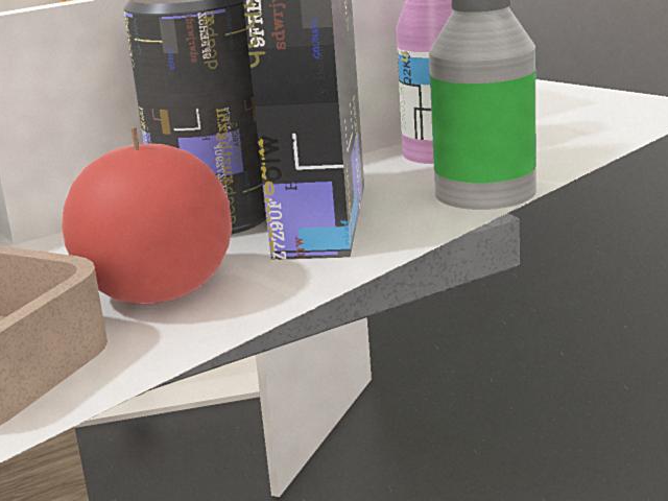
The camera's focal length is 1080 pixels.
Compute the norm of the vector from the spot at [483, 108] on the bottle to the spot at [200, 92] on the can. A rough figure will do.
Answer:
Close to 14cm.
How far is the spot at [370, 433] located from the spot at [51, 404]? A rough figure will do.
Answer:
Around 152cm, point to point.
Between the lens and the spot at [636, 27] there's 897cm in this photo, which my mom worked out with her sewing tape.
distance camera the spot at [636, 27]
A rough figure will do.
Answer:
The camera is 897cm from the spot at [636, 27].
